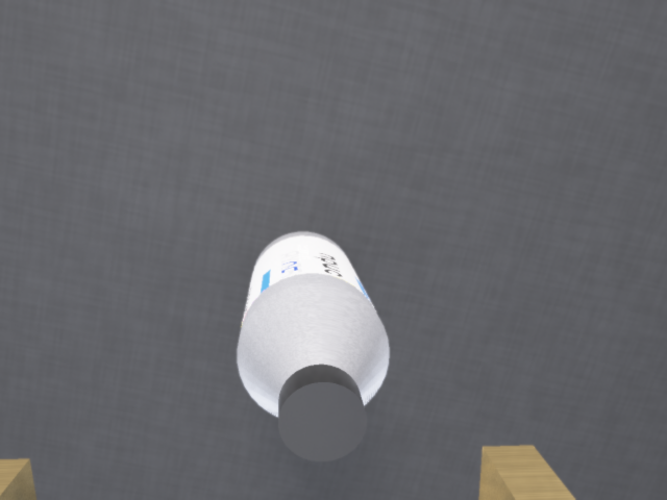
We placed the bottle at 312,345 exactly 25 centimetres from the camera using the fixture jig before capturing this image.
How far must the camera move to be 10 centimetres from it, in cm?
15 centimetres
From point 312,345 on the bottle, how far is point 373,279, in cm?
20.6 centimetres
